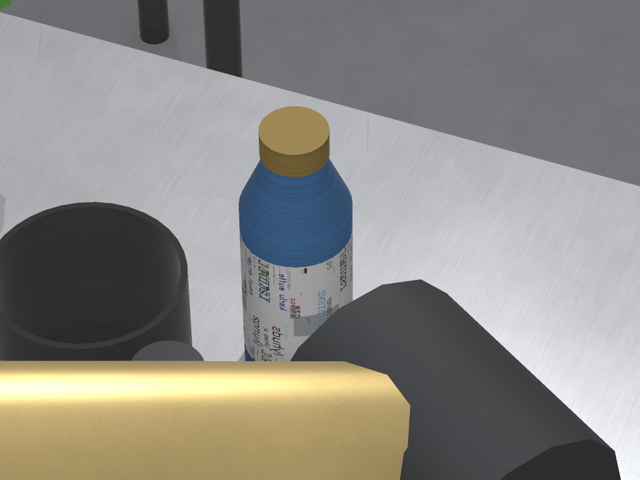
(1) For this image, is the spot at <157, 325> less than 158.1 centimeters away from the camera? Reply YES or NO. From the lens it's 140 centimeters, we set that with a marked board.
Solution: YES
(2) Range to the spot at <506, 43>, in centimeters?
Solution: 316 centimeters
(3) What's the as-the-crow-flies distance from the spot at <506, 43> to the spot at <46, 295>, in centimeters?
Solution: 172.3 centimeters
